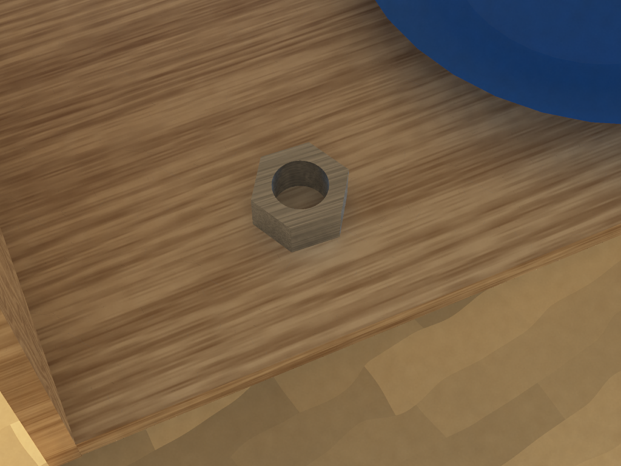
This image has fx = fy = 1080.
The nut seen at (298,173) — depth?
0.396 metres
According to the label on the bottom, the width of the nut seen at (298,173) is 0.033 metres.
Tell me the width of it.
0.033 metres
